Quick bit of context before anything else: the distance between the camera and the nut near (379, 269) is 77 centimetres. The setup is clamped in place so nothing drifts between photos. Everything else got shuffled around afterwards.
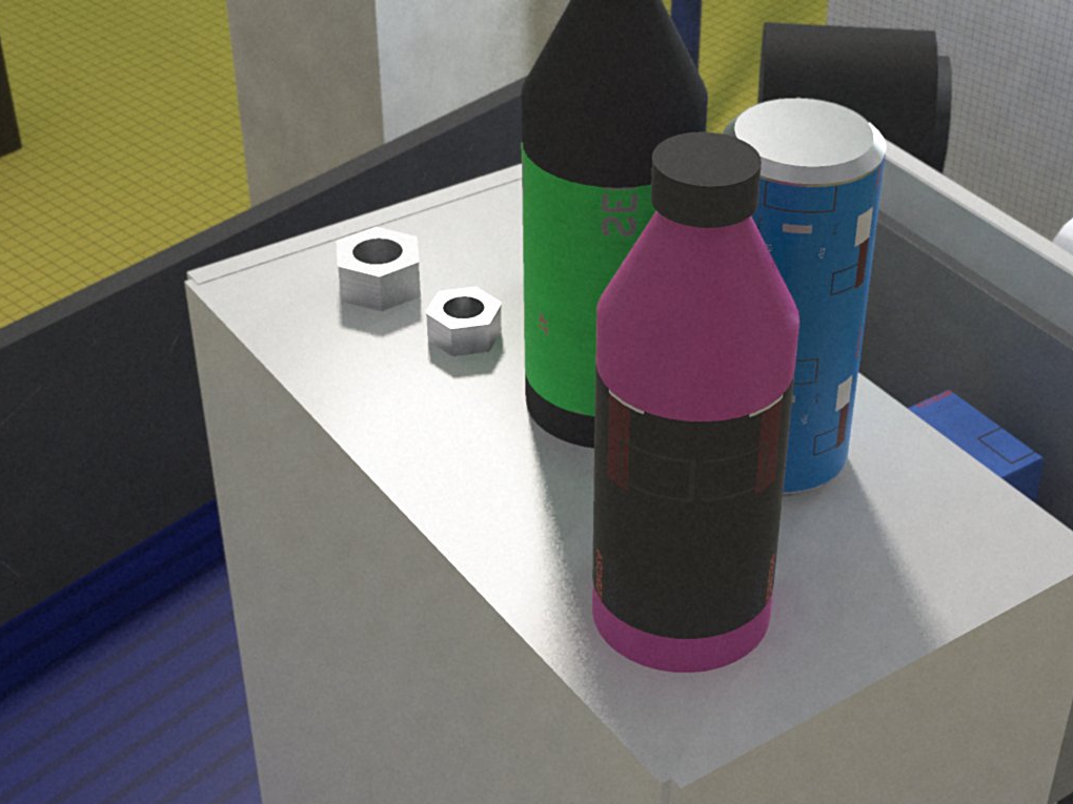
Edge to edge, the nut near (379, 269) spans 3 centimetres.
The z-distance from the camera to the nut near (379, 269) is 77 centimetres.
